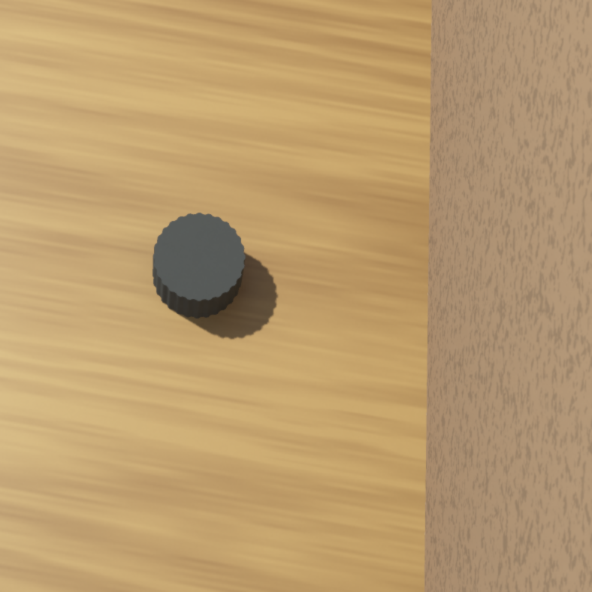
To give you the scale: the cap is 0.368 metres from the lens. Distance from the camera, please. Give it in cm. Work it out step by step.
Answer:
Depth = 36.8 cm (from the question)
So the depth is 36.8 cm.
